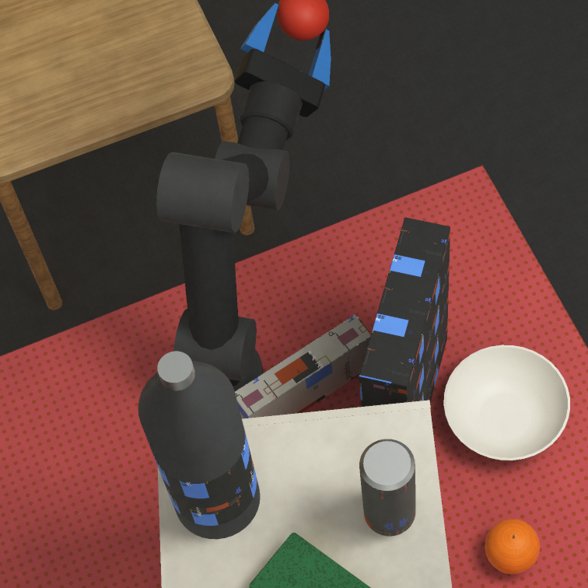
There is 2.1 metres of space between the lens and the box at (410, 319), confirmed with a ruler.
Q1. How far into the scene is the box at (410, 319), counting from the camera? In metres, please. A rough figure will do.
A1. 2.1 metres

